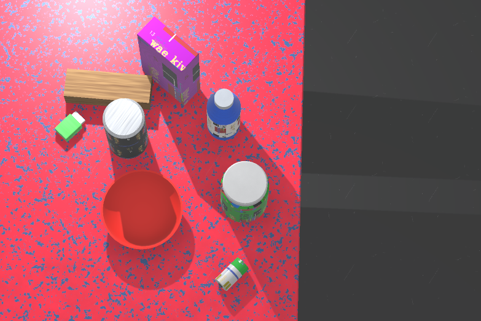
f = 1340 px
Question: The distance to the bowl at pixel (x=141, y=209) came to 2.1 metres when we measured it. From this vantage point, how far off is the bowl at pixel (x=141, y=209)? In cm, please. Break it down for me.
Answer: Depth ≈ 210.0 cm (your figure)
Answer: 210.0 cm
